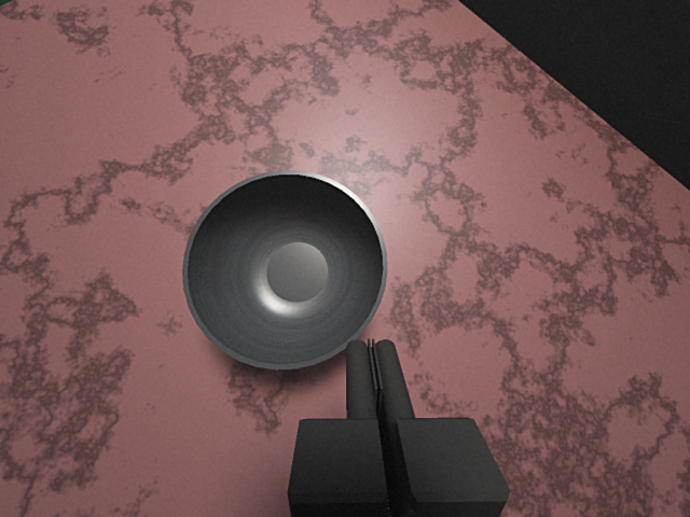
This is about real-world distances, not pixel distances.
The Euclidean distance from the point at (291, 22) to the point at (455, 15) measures 18.2 cm.
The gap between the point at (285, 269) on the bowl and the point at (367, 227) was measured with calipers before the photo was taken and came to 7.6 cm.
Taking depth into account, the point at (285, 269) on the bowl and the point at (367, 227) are 7.6 cm apart.
